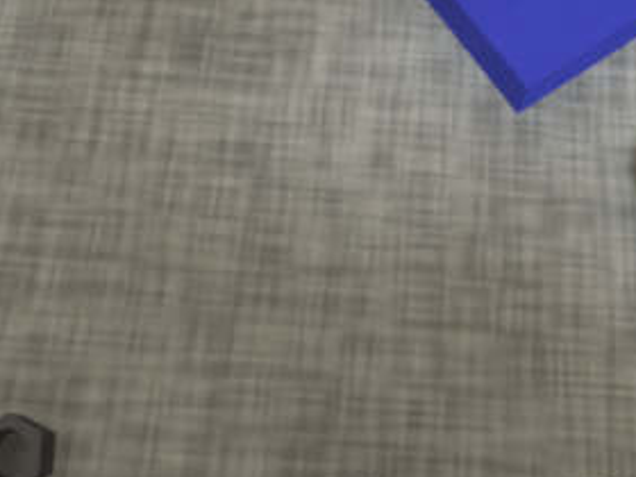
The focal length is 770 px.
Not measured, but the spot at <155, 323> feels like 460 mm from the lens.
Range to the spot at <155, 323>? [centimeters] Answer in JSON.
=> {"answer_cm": 12}
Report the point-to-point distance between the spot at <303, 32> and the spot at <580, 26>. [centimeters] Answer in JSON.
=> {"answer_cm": 4.7}
